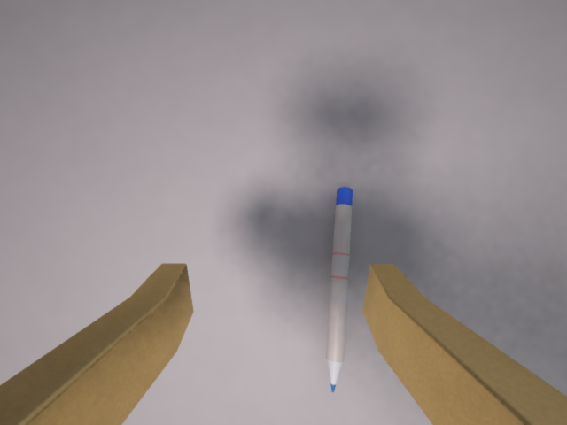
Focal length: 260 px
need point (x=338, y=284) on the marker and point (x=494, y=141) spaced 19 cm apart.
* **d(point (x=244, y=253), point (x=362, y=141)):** 13.5 cm
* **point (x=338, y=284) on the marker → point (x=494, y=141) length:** 17.1 cm
